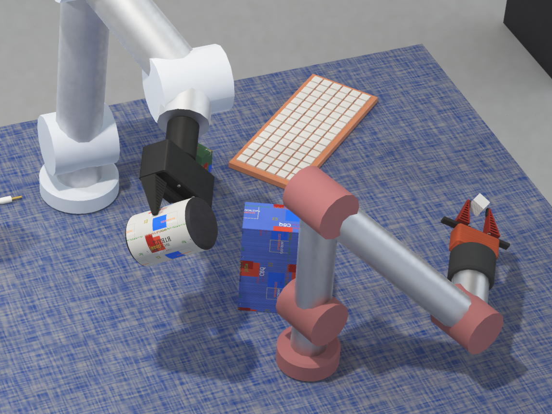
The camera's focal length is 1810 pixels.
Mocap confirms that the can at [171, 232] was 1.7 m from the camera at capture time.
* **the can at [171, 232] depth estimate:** 1.7 m
